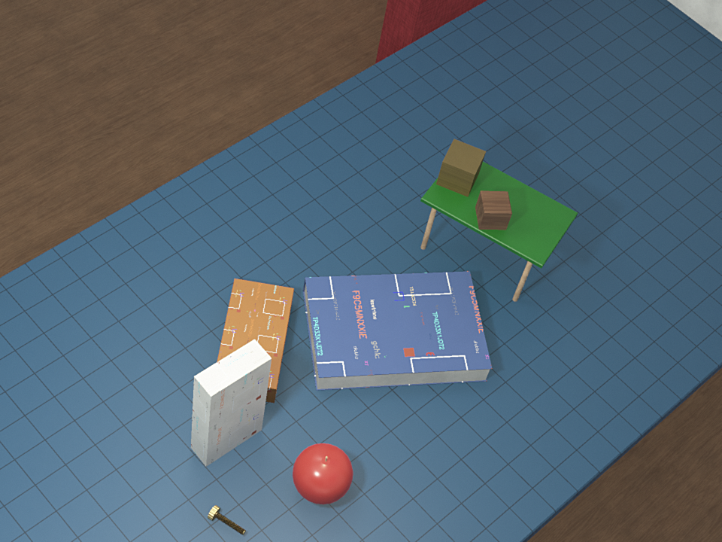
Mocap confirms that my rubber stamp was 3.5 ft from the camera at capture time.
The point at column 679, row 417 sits 8.4 ft from the camera.
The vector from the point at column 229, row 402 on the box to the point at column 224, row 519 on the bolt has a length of 0.5 ft.
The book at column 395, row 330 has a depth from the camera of 5.7 ft.
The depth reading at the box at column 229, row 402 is 5 ft.
